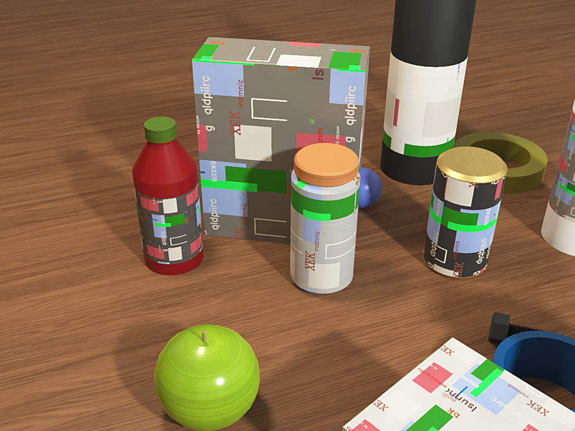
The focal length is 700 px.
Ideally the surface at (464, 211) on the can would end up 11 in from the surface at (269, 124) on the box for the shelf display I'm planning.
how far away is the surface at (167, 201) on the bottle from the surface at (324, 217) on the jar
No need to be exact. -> Roughly 6 in in a straight line.
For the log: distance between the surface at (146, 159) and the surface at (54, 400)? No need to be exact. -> It comes to 9 in.
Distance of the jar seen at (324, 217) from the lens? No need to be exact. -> Close to 25 in.
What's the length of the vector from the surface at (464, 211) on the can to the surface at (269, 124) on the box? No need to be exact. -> I get 8 in.
